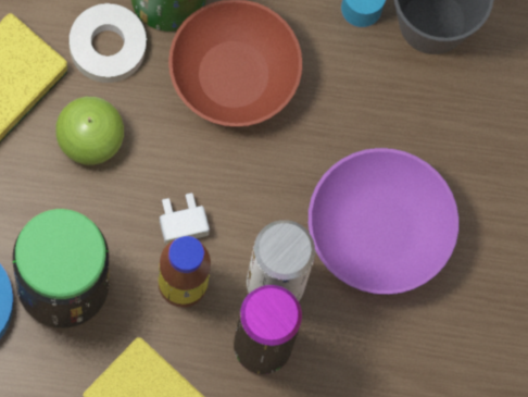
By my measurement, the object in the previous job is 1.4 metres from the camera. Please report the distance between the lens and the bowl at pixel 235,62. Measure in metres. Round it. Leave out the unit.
2.4
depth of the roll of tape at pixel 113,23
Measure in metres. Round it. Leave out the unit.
2.4
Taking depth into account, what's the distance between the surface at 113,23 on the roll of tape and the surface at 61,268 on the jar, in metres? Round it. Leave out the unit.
0.3
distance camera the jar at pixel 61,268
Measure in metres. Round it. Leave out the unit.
2.2
